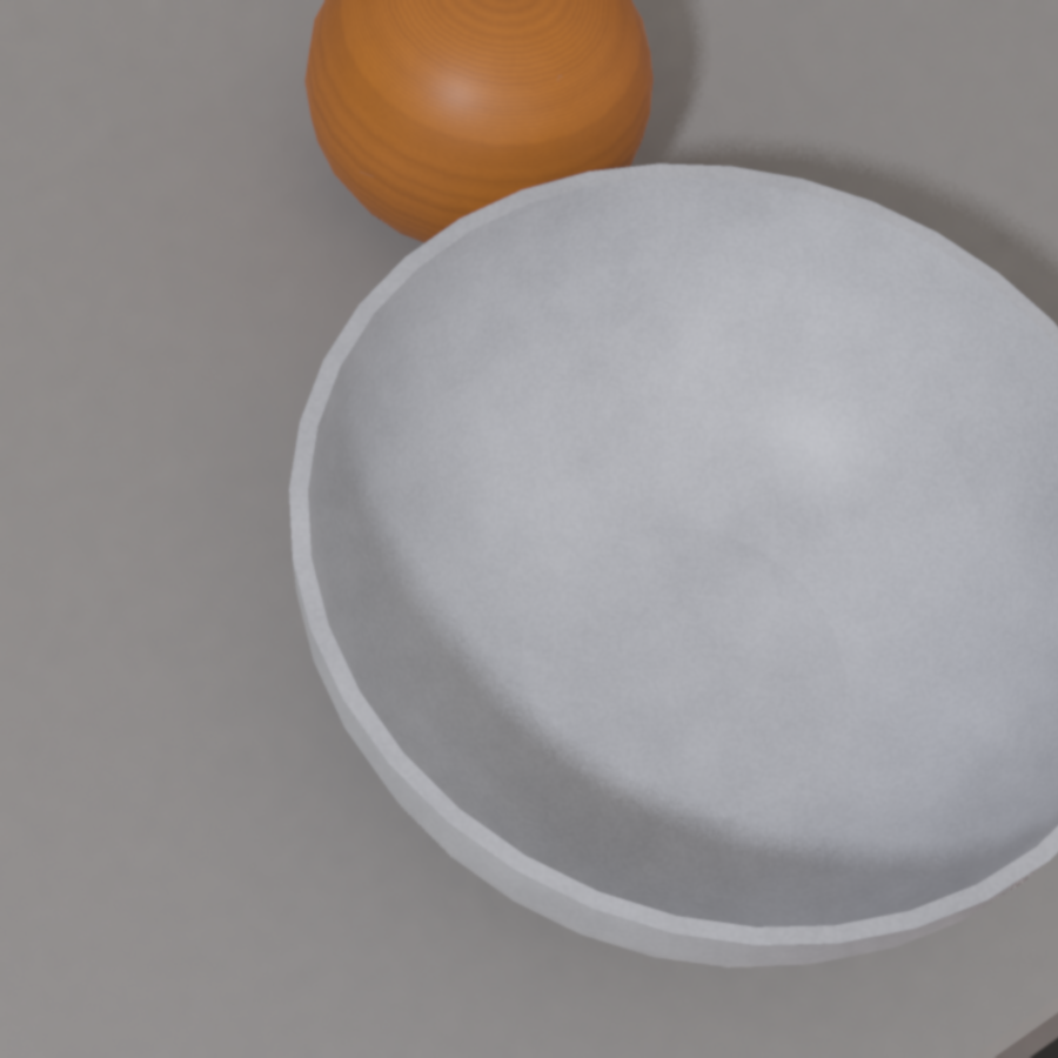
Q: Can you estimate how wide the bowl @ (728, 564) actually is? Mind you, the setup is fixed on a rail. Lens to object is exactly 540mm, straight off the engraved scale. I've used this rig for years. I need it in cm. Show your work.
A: Distance = 54.0 cm (as stated)
Opposite edges: (414, 250), (1034, 871)
Apparent size = √((1034 - 414)² + (871 - 250)²) = 878 px
Focal length ≈ 3160 px
Physical size = distance × apparent size / focal length = 54.0 × 878 / 3160 = 15.0 cm
